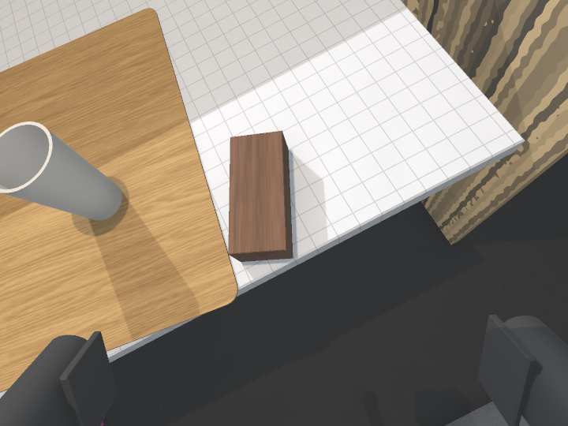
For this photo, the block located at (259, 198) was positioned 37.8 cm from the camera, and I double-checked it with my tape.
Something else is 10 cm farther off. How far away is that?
Going by the figure you gave, it's 47.8 cm.
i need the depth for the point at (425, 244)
108.2 cm.
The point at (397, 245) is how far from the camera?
That's 109.5 cm.
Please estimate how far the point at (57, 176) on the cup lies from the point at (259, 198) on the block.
It comes to 20.2 cm.
